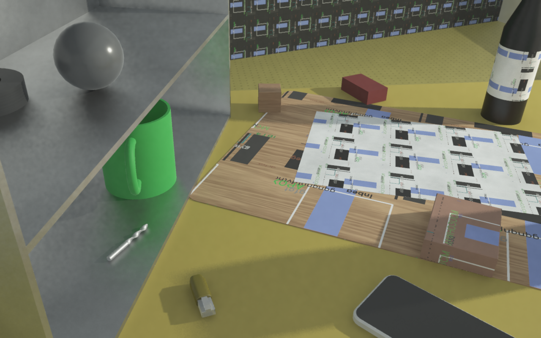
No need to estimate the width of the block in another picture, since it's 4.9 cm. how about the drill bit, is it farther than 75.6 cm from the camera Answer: No
